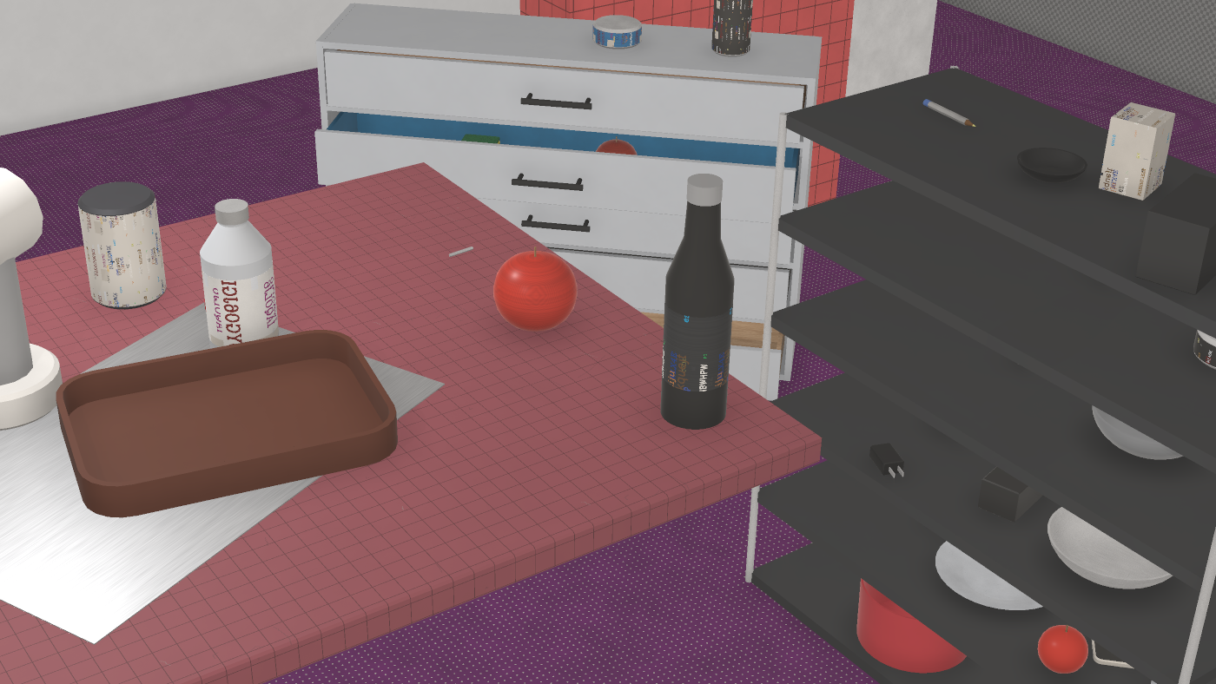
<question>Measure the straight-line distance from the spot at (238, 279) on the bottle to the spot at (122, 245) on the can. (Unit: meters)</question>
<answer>0.17 m</answer>
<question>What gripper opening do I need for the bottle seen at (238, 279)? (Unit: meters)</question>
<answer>0.06 m</answer>
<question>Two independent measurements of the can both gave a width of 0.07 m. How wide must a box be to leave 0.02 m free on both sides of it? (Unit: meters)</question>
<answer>0.11 m</answer>
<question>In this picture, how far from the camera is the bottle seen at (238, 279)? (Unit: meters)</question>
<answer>1.51 m</answer>
